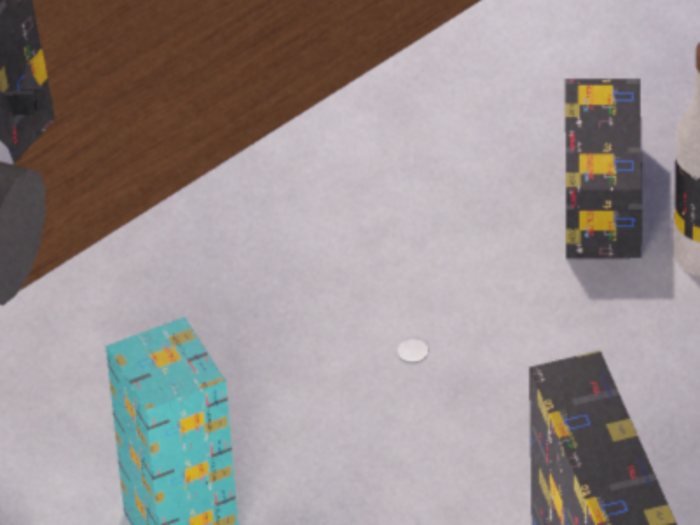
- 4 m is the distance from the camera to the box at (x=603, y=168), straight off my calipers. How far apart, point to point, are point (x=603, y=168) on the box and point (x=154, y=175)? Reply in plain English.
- It comes to 1.53 m.
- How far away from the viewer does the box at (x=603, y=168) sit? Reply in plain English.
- It's 4 m away.
